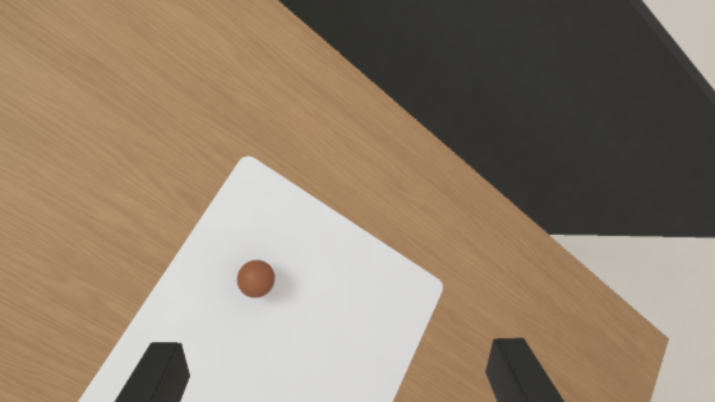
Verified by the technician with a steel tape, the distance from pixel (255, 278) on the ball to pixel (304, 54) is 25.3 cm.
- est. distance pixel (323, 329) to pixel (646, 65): 51.6 cm
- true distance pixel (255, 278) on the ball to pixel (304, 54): 25.3 cm
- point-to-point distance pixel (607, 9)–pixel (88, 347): 65.4 cm
